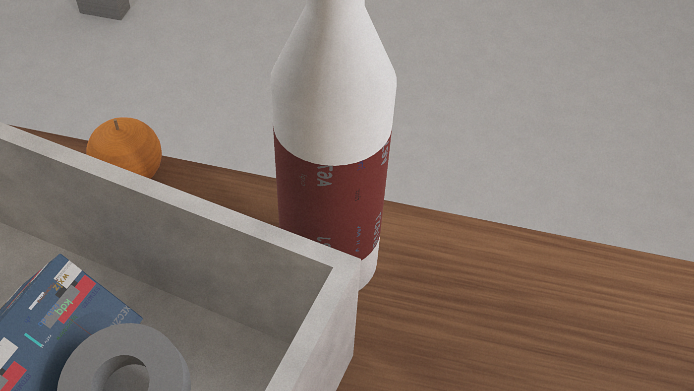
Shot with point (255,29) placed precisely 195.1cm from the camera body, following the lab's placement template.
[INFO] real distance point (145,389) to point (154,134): 18.3cm
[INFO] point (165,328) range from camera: 45.8cm
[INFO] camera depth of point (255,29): 195.1cm
